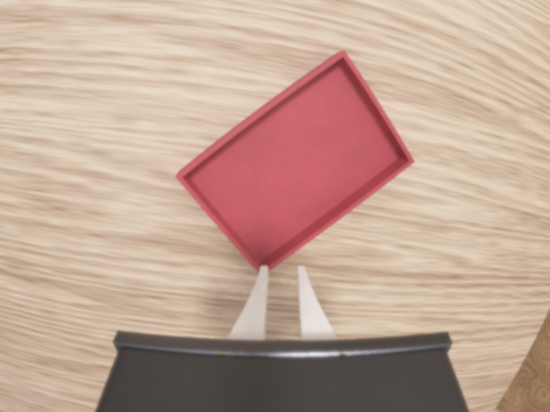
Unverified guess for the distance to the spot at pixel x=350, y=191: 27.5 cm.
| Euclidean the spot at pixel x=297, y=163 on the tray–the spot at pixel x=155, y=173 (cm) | 11.5 |
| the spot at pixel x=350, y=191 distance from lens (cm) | 30.6 |
